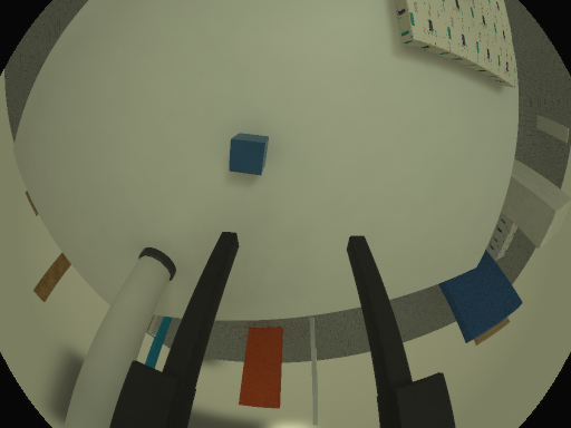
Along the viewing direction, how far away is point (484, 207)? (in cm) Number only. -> 26.2
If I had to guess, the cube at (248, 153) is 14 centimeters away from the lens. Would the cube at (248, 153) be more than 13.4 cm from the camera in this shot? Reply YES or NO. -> YES
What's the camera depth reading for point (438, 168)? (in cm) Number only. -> 23.1
